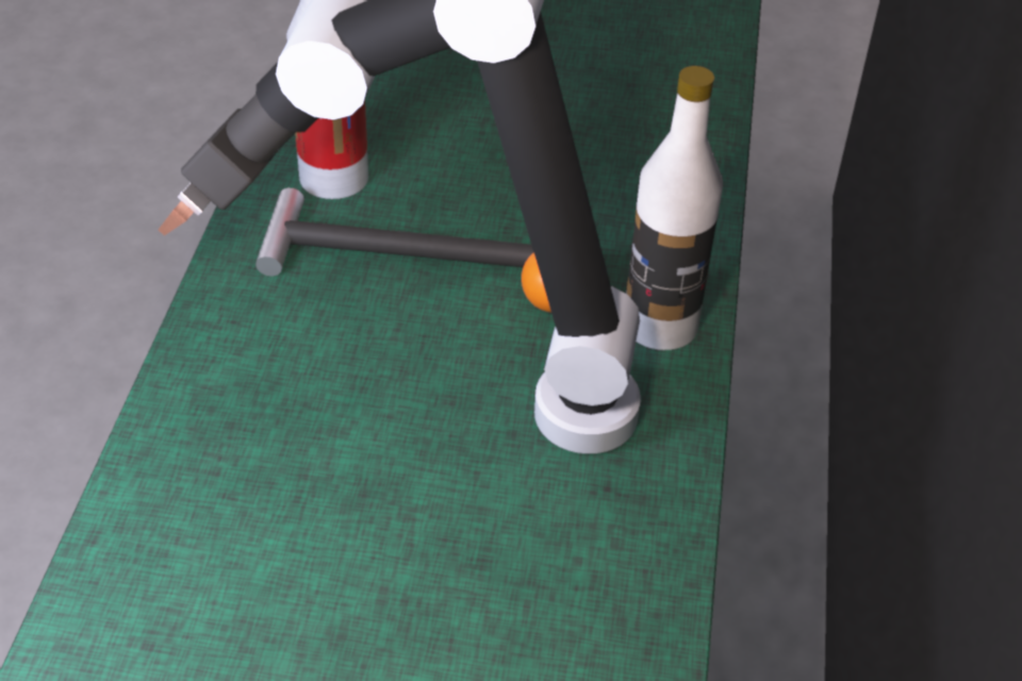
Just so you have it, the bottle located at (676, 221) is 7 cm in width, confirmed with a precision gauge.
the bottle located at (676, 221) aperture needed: 7 cm
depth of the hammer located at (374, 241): 148 cm
